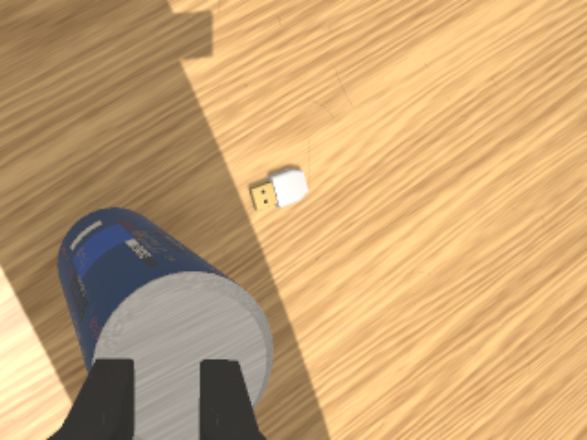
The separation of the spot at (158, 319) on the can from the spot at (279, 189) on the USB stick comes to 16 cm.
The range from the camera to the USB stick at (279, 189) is 30.4 cm.
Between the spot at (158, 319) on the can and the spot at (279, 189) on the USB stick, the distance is 16 cm.
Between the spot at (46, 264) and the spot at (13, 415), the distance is 7.6 cm.
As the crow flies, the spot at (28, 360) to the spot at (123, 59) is 15.2 cm.
